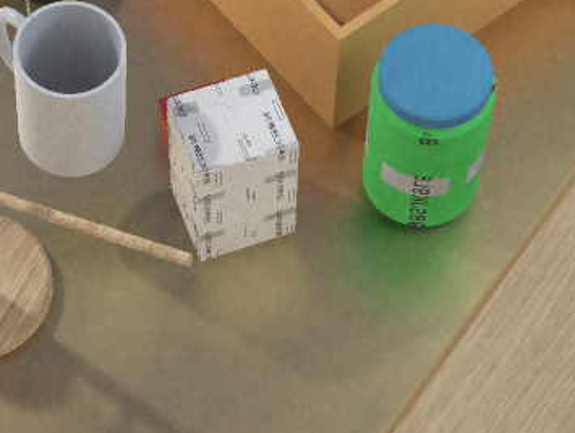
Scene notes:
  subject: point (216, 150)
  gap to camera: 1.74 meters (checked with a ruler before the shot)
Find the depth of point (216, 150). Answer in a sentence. That's 1.74 meters.
